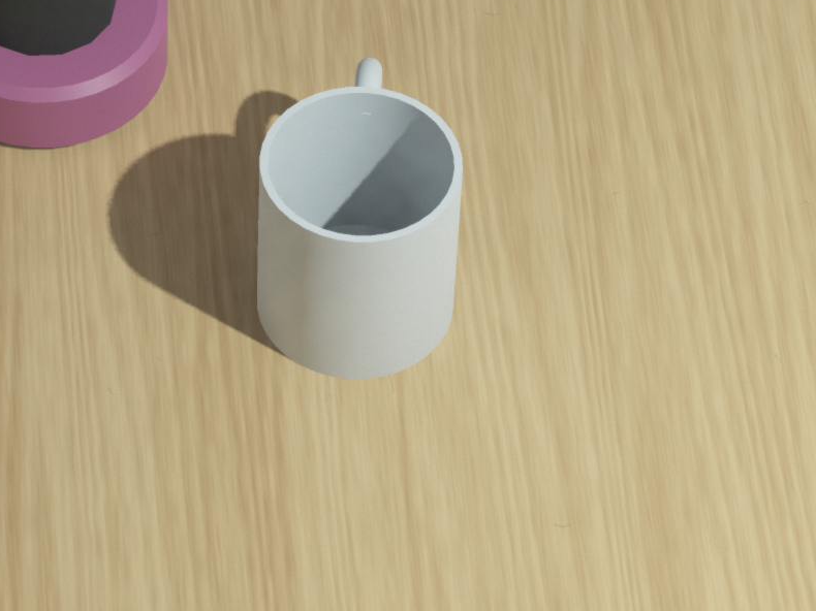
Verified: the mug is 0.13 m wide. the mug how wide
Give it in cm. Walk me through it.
Physical span: about 13.0 cm (as stated)
No estimate is needed, so the answer is 13.0 cm.
